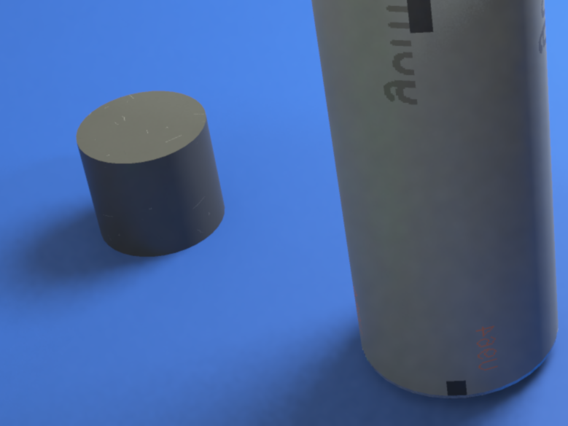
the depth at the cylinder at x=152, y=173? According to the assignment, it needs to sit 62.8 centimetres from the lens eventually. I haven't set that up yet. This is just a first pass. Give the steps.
True span ≈ 3.7 cm
Edge pixels: (89, 187), (215, 159)
Span in pixels = √((215 - 89)² + (187 - 159)²) = 129 px
Focal length ≈ 1460 px
Depth = focal length · true span / span in pixels = 1460 · 3.7 / 129 = 41.9 cm
